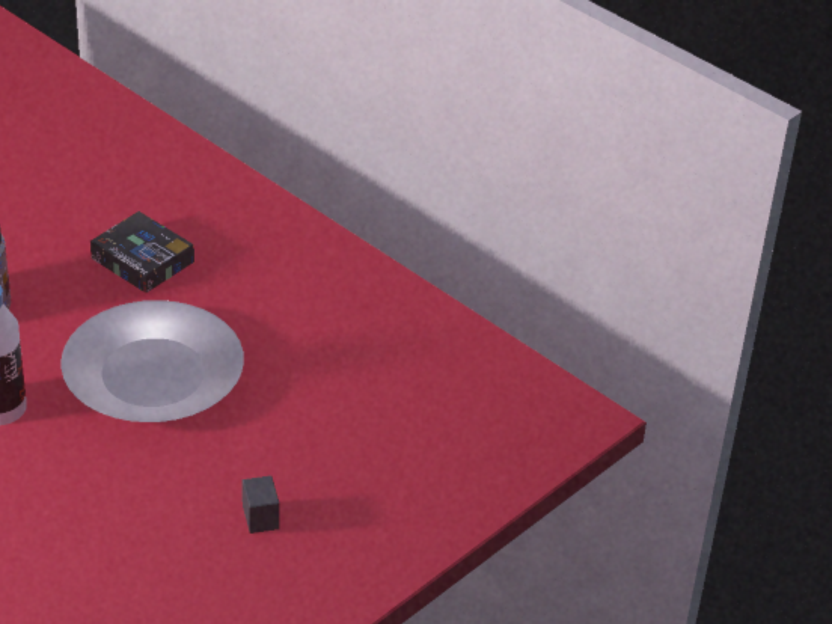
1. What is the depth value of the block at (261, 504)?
~1.85m
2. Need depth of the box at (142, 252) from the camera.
~2.13m
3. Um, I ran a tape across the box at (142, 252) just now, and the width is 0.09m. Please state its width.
0.09m
